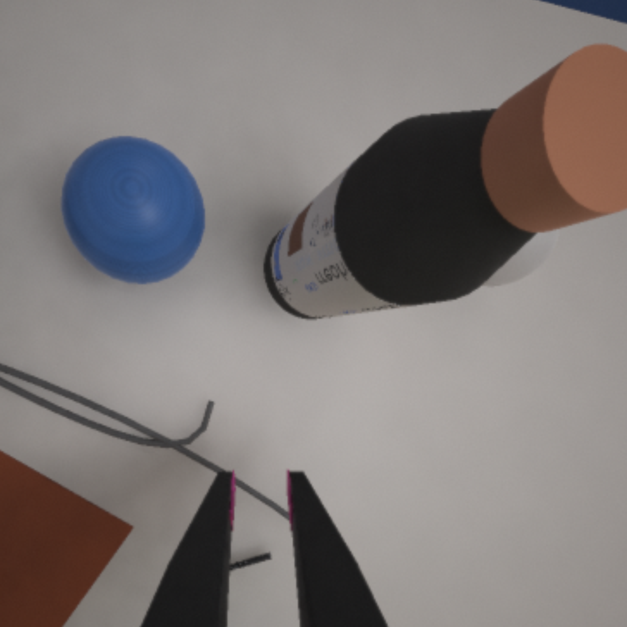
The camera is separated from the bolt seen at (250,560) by 7 inches.
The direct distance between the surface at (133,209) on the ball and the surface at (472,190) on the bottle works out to 4 inches.
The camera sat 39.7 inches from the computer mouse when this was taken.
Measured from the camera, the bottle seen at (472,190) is 3.7 inches away.
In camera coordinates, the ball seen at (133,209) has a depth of 4.9 inches.
